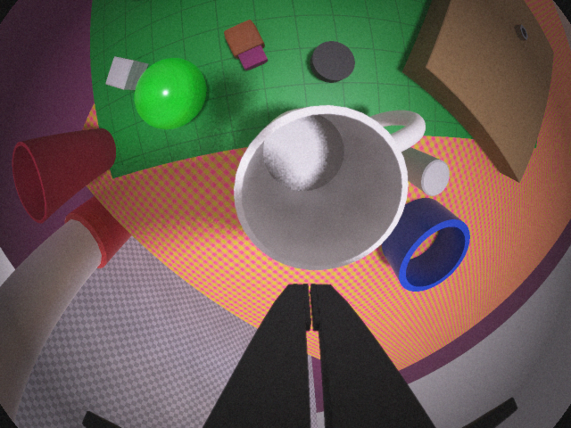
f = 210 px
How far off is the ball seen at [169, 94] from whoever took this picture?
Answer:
10.2 centimeters
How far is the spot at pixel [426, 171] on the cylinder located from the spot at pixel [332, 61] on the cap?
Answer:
10.2 centimeters
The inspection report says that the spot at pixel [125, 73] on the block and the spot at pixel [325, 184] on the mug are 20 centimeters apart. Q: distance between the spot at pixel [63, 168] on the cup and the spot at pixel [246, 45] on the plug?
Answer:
16.7 centimeters
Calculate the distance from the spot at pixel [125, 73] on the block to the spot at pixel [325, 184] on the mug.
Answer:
20 centimeters
